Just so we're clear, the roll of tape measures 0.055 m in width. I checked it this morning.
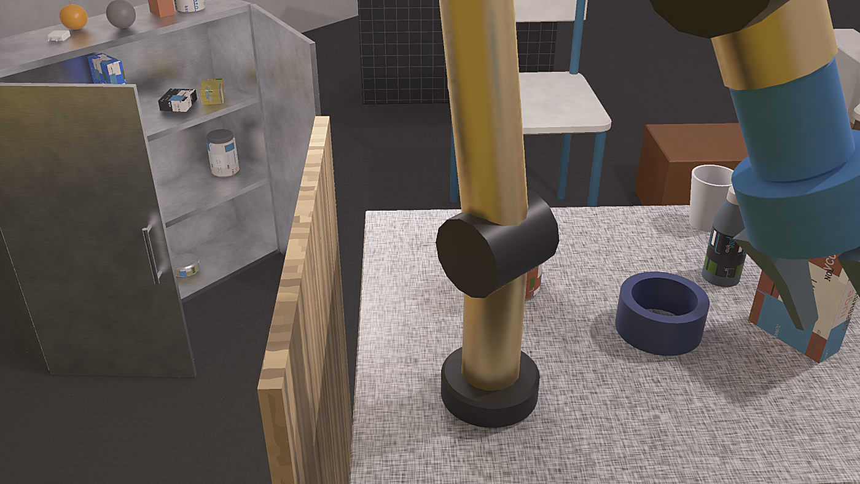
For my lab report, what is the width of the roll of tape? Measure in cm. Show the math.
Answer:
Physical size ≈ 5.5 cm (given)
So the width is 5.5 cm.
